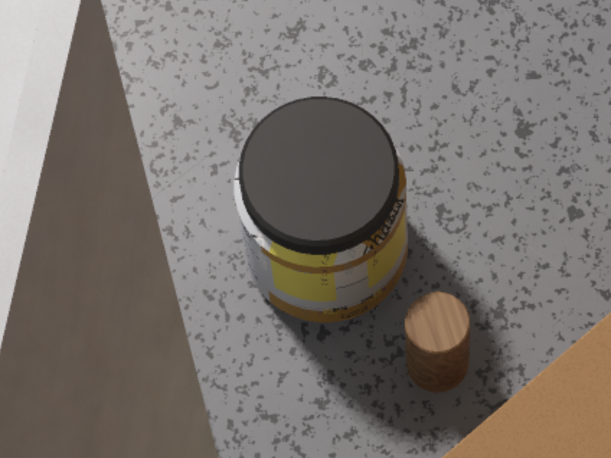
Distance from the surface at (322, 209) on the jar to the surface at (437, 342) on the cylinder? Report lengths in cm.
7.9
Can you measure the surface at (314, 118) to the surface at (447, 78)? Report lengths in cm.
13.3
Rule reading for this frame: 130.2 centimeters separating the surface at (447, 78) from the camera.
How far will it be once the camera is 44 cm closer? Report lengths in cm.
86.2
